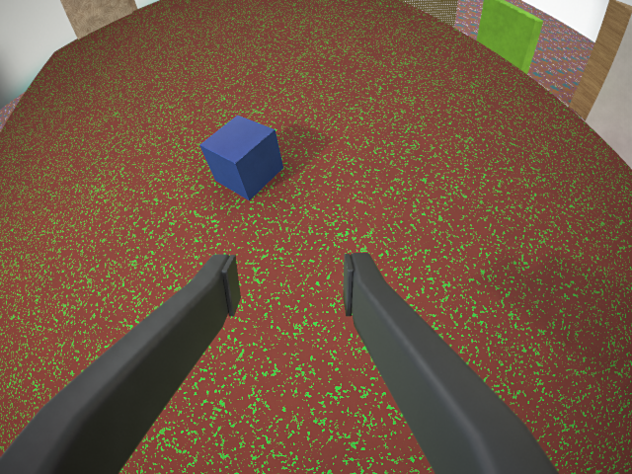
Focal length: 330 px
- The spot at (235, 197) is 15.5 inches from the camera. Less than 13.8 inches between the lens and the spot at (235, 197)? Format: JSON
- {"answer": false}
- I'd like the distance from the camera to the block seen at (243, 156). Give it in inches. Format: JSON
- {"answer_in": 13.3}
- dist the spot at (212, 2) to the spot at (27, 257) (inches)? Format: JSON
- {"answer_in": 42.6}
